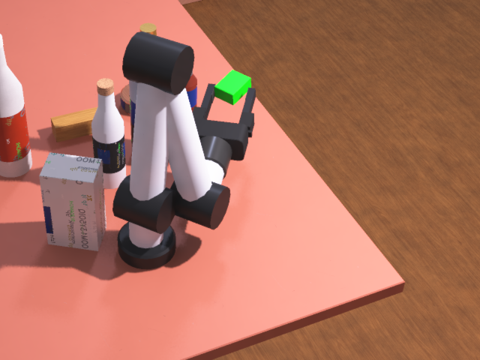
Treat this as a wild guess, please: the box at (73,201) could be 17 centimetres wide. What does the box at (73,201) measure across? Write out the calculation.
Distance ~ 164.9 cm
Edge pixels: (43, 203), (104, 199)
Span in pixels = sqrt((104 - 43)**2 + (203 - 199)**2) = 61 px
Focal length ~ 940 px
Physical span = distance * span in pixels / focal length = 164.9 * 61 / 940 = 10.7 cm
